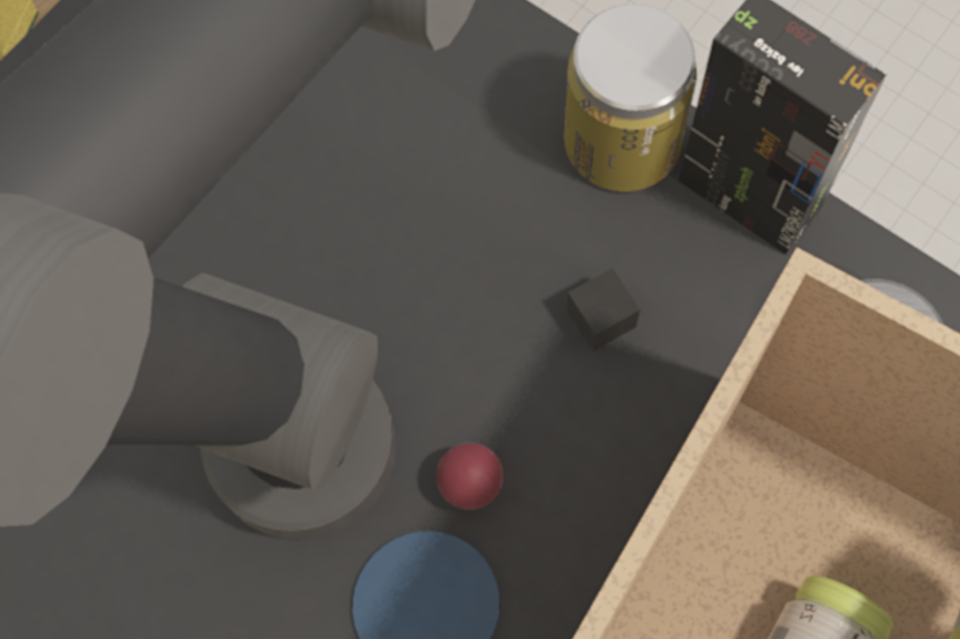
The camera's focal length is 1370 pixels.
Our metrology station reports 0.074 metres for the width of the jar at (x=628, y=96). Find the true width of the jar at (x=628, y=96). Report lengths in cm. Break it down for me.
Physical span = 7.4 cm (your figure)
There's nothing to calculate: the width is 7.4 cm.
